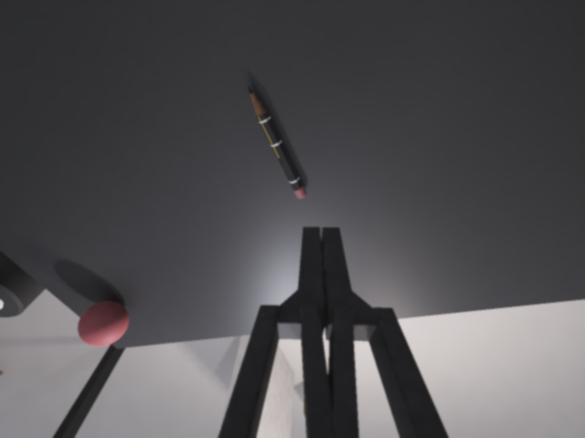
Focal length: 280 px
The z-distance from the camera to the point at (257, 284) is 13 inches.
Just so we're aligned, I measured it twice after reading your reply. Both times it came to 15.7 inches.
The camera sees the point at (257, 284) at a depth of 15.7 inches.
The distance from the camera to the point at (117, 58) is 9.4 inches.
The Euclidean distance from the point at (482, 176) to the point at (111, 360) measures 96 inches.
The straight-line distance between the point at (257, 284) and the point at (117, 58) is 11.7 inches.
